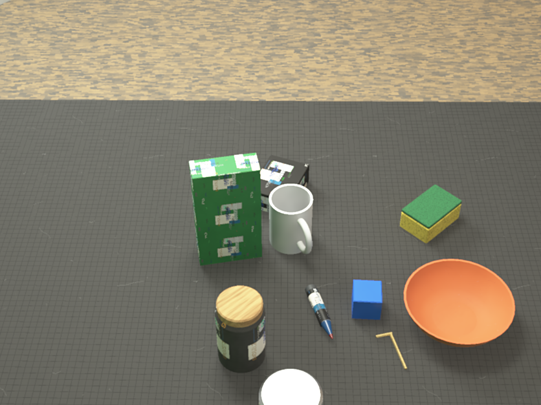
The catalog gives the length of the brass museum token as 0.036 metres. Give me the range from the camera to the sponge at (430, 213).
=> Roughly 1.36 metres from the viewpoint.
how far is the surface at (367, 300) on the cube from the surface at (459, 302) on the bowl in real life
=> Estimated: 0.15 metres.
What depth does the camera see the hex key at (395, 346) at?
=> Approximately 1.22 metres.
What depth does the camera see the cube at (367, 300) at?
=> The camera is 1.24 metres from the cube at (367, 300).
